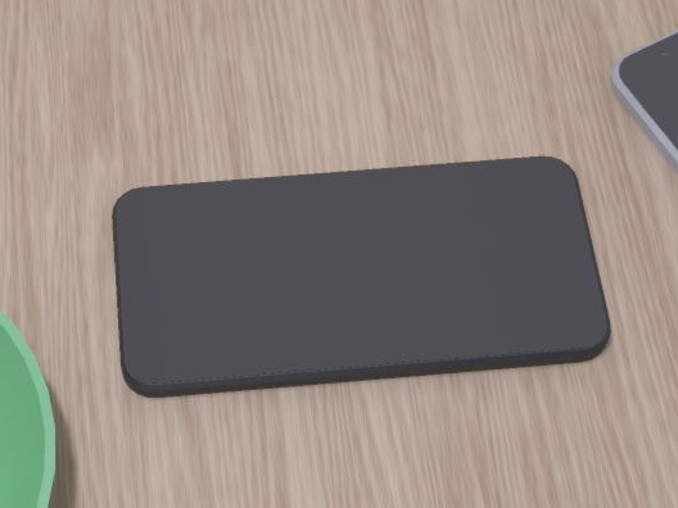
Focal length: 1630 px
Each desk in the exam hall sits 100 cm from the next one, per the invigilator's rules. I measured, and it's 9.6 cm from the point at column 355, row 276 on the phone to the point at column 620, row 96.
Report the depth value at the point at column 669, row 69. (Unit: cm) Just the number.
46
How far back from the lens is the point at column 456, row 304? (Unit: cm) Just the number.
42
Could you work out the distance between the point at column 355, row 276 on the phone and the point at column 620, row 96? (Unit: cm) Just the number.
9.6
